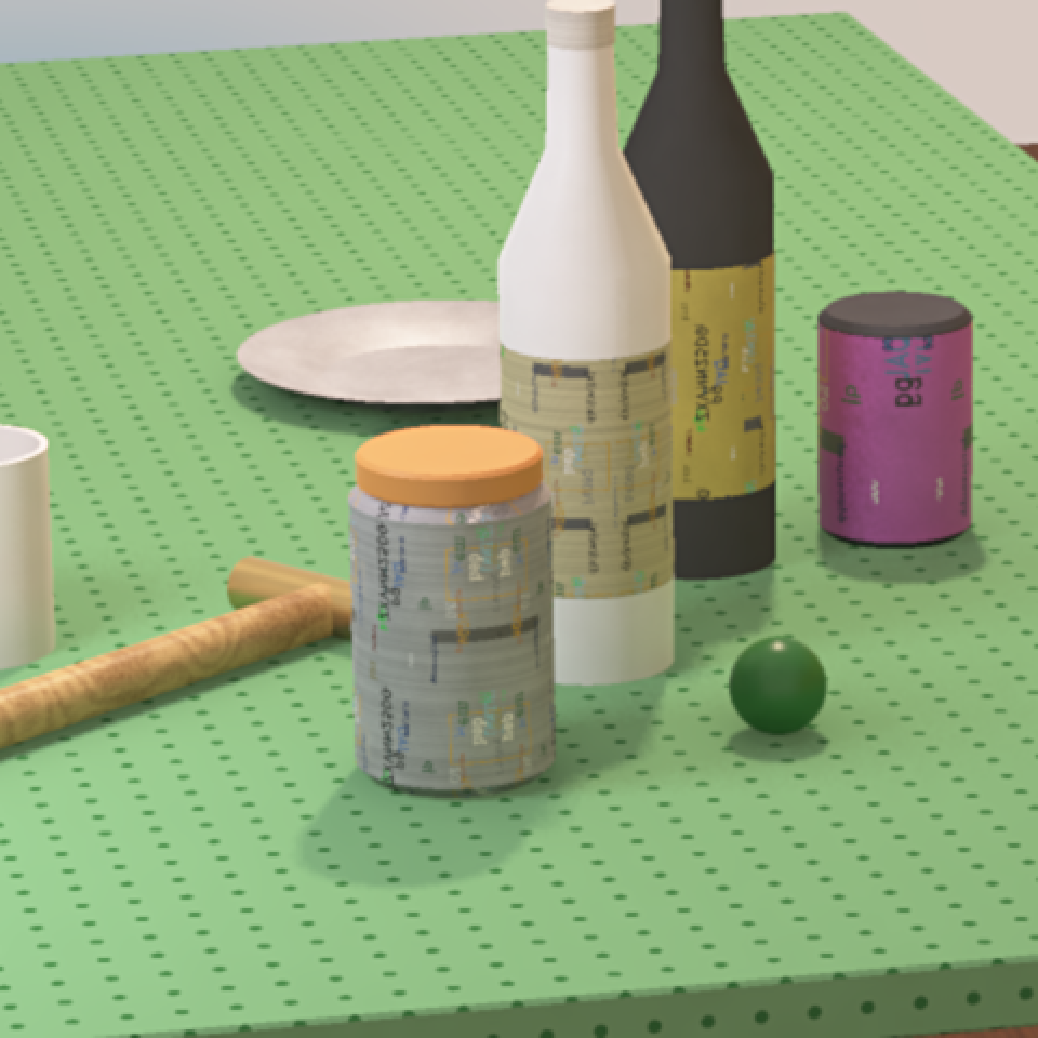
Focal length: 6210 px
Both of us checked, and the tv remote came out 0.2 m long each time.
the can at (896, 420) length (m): 0.12
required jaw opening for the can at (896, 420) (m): 0.07
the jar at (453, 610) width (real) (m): 0.08
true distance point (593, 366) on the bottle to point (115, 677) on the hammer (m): 0.25
